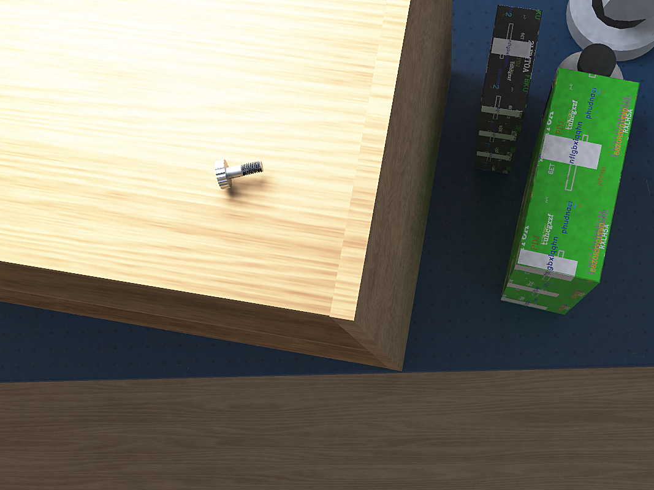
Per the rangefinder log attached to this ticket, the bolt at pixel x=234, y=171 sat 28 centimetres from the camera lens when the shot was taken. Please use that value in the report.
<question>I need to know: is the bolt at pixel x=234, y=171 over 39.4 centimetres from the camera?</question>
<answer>No</answer>
